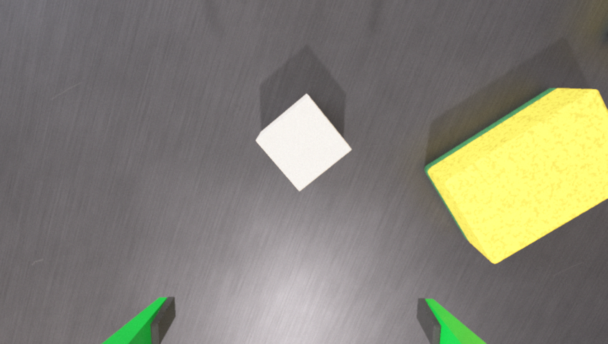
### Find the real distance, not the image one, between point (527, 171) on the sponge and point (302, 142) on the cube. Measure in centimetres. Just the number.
12.2

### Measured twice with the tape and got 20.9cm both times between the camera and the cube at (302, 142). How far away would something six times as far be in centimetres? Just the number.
125.4

